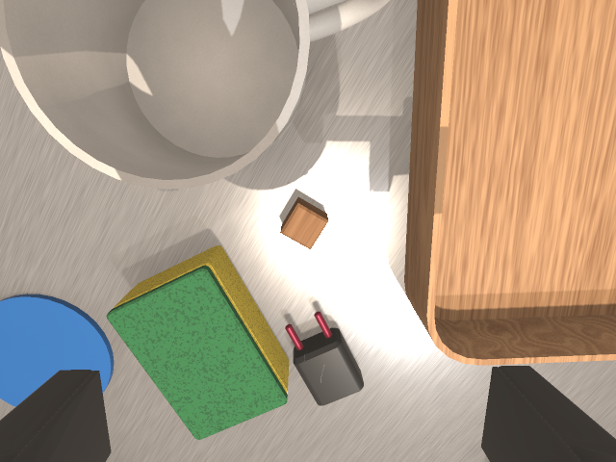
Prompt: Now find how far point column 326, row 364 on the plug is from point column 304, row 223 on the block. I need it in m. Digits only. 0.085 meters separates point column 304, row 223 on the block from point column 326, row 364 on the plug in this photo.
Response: 0.085

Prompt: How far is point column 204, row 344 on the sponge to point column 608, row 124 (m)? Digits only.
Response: 0.241

